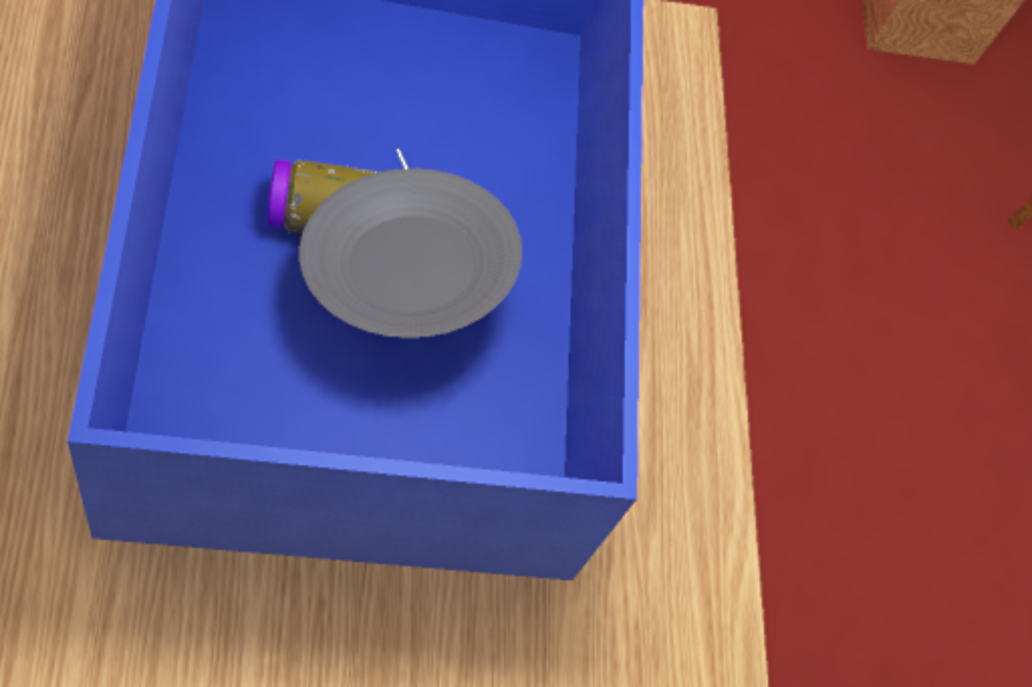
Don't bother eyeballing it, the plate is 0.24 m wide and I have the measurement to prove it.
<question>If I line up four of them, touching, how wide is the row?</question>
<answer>That comes to 0.96 m.</answer>
